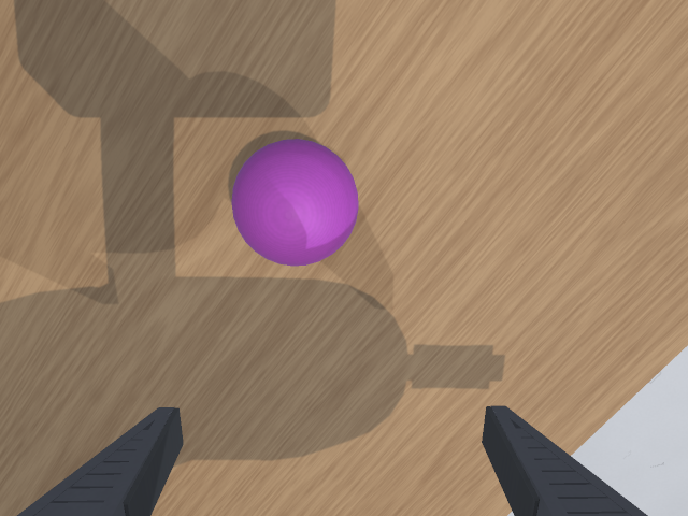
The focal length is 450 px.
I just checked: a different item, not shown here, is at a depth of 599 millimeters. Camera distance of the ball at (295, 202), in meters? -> 0.101
